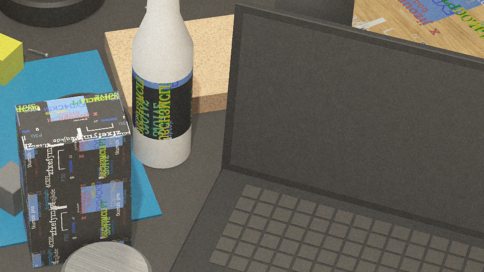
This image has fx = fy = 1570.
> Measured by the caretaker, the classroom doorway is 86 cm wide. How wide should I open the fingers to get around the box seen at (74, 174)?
Looks like 10 cm.
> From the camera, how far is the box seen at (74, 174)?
Looks like 143 cm.
